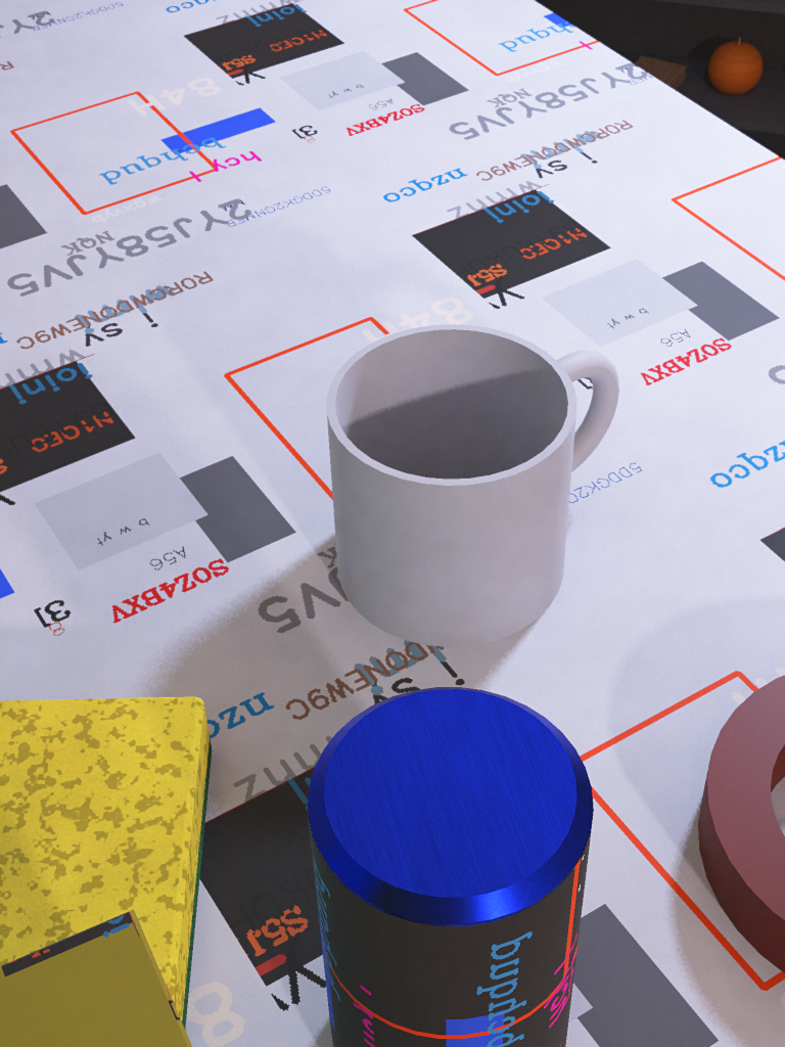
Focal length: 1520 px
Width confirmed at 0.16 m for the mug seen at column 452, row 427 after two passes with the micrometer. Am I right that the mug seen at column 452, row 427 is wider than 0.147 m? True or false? true
